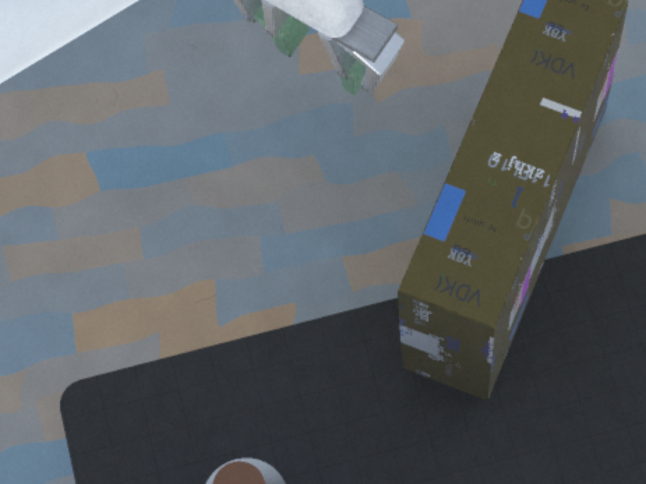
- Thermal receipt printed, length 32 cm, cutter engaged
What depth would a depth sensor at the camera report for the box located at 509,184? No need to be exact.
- 112 cm
